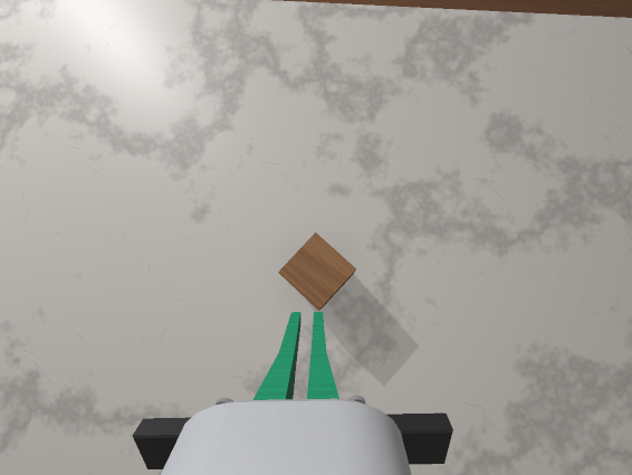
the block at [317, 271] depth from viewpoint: 238mm.
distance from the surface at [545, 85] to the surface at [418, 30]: 149mm.
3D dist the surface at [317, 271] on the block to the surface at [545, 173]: 255mm.
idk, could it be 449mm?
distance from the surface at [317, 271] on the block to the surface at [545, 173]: 255mm.
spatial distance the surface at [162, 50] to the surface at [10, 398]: 400mm.
